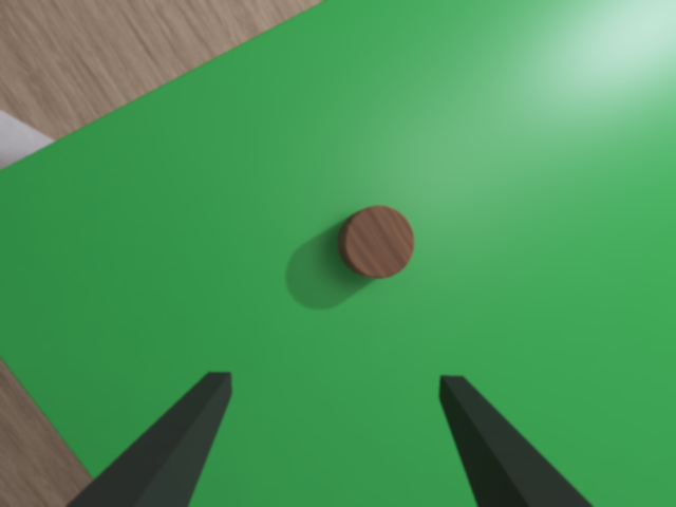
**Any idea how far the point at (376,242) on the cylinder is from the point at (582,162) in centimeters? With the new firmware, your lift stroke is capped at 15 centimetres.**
20 centimeters

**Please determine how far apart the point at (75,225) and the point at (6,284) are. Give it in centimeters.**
5.3 centimeters

